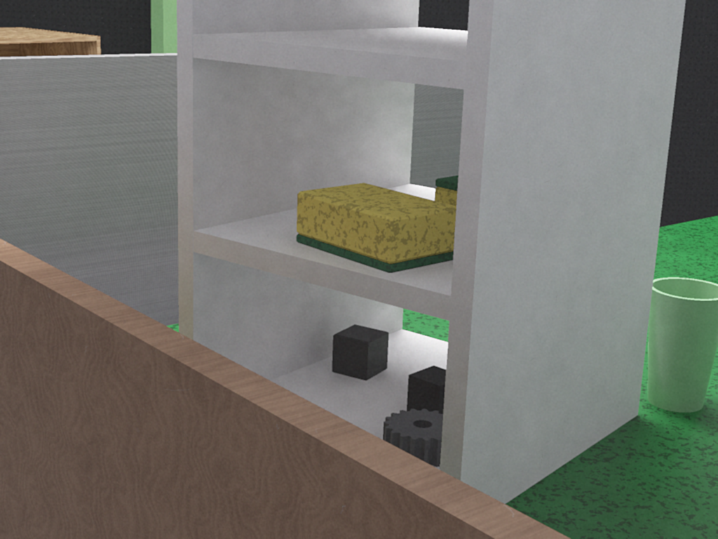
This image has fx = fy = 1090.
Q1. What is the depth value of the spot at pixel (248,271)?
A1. 85.1 centimetres

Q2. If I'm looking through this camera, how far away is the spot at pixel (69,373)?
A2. 58.7 centimetres

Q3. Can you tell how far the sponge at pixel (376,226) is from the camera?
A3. 70.6 centimetres

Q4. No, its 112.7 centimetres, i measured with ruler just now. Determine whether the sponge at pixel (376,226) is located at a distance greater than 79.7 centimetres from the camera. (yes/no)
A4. yes

